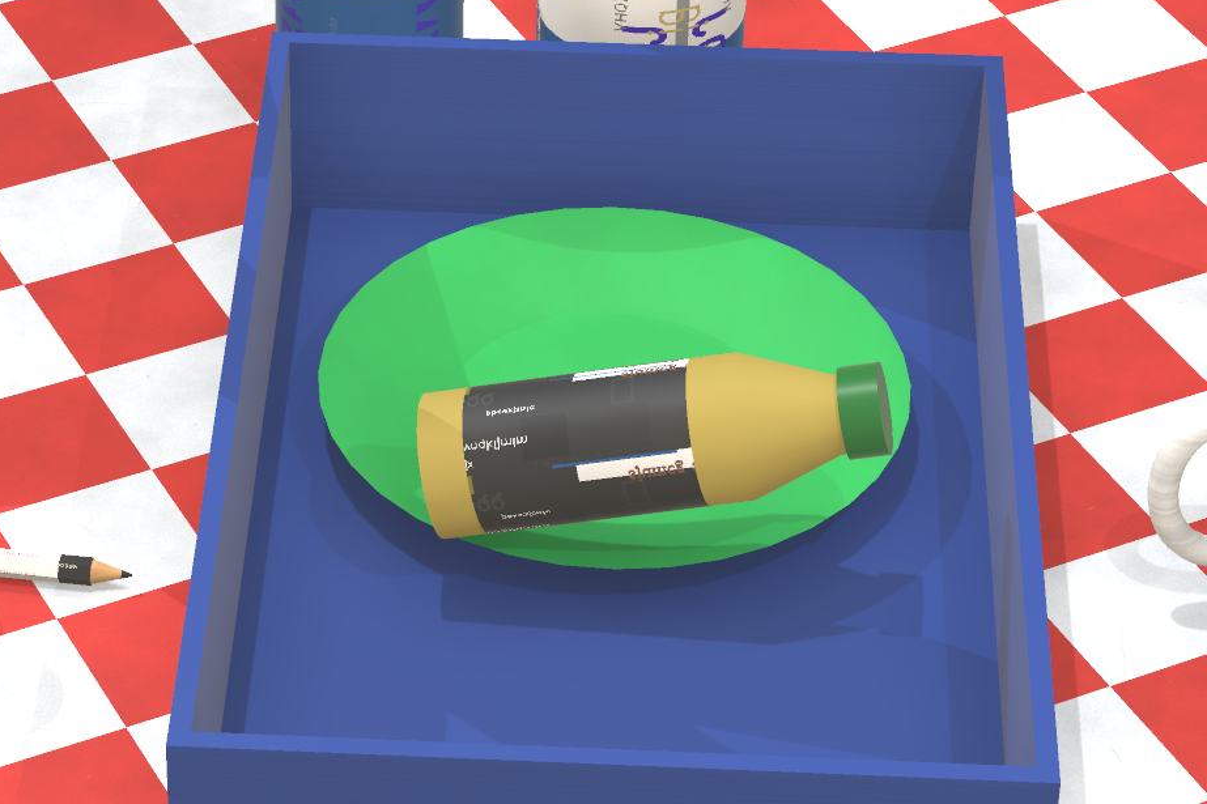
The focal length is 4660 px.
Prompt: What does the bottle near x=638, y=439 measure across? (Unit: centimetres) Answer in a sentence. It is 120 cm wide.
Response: I think there's been a mix-up: it looks like 5 cm, not 120 cm.

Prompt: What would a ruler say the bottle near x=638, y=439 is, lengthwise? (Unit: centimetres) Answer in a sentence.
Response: It measures roughly 15 cm.

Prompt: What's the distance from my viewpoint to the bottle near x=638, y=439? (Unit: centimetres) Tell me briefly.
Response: Close to 148 cm.

